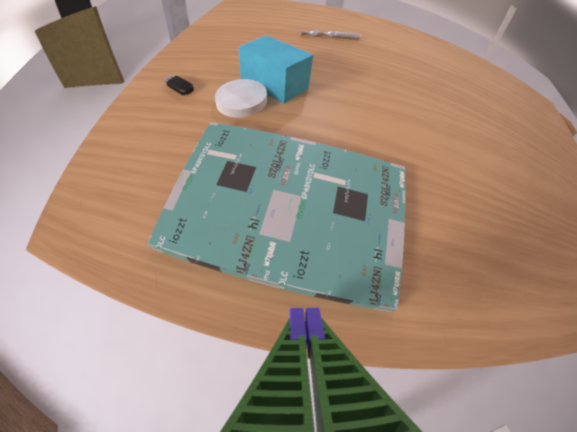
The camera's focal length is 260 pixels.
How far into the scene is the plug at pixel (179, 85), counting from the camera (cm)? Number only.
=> 26
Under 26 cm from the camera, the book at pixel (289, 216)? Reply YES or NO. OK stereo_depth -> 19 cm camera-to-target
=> YES
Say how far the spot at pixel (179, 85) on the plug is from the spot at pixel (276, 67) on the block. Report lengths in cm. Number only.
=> 12
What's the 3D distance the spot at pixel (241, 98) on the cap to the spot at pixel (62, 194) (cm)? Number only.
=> 22
